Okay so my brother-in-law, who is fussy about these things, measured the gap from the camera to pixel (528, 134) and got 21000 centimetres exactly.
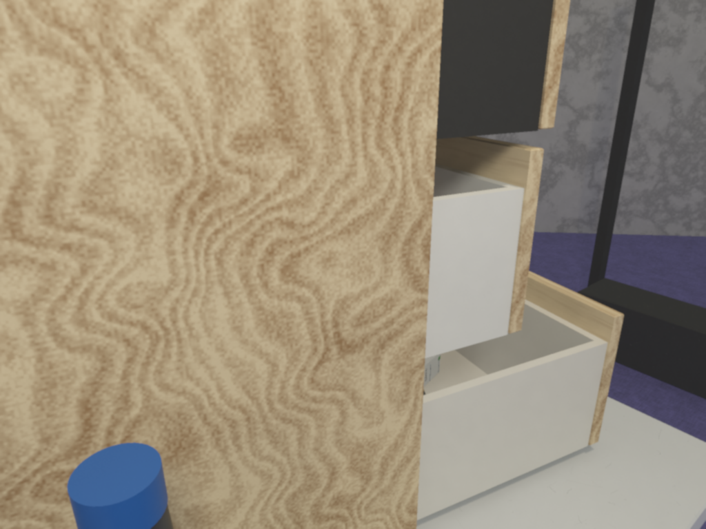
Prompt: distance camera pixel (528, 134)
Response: I think there's been a mix-up: it looks like 301.6 centimetres, not 21000 centimetres.

